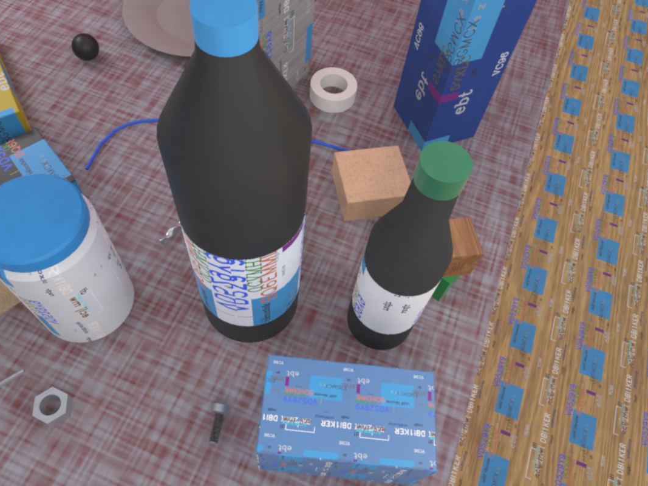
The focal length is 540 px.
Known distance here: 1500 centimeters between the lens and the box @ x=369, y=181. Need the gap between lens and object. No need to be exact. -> That 1500 centimeters doesn't fit this picture. I'd estimate 55 centimeters.
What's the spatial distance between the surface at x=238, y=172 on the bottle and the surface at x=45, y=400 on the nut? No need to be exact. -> around 29 centimeters
